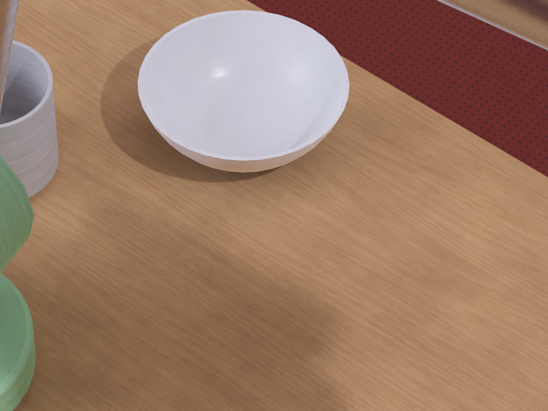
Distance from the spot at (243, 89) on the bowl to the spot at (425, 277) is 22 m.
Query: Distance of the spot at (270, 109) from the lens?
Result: 166 centimetres
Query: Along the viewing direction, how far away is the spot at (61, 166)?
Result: 162 centimetres
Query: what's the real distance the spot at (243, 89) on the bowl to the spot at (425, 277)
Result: Roughly 22 centimetres. The 22 m figure must have the wrong number or unit.
